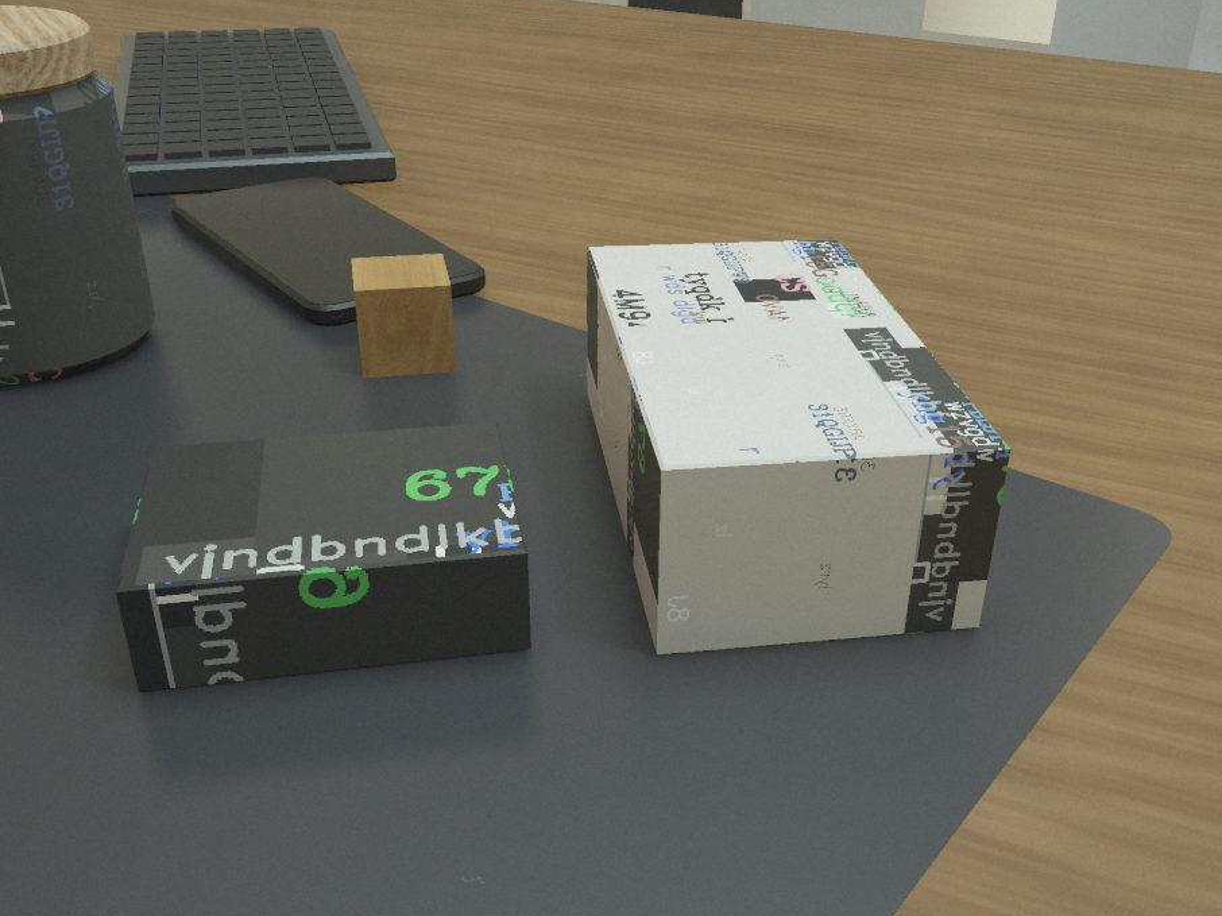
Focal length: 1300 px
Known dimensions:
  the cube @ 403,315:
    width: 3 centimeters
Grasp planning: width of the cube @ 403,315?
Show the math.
True size = 3.0 cm (given)
There's nothing to calculate: the width is 3.0 cm.
